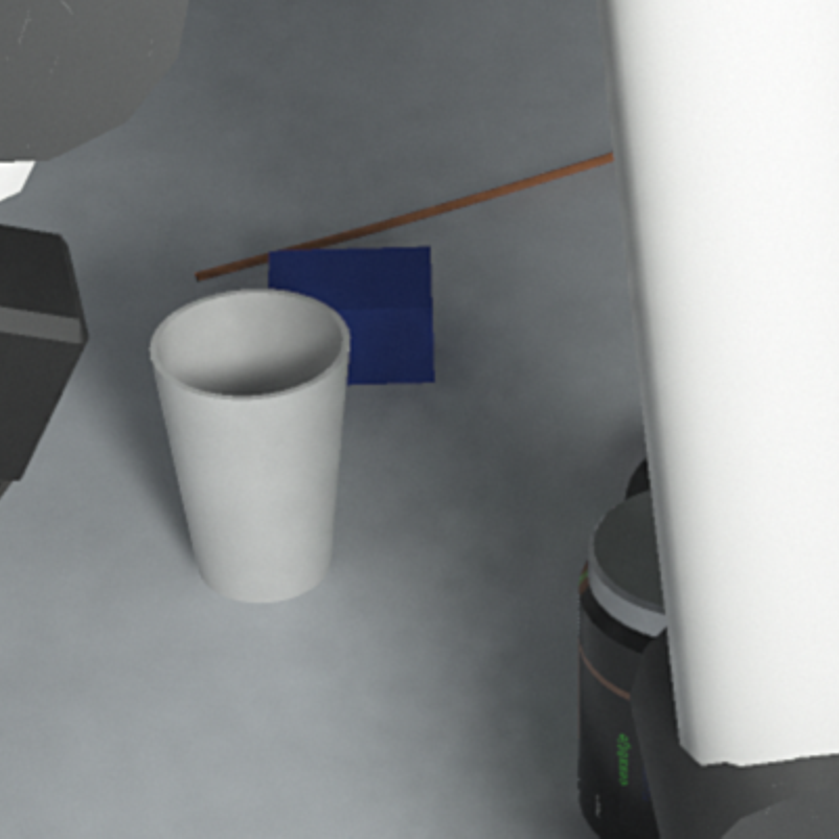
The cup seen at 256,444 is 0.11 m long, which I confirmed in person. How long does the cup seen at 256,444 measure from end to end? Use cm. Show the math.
Physical size ≈ 11.0 cm (given)
Answer: 11.0 cm
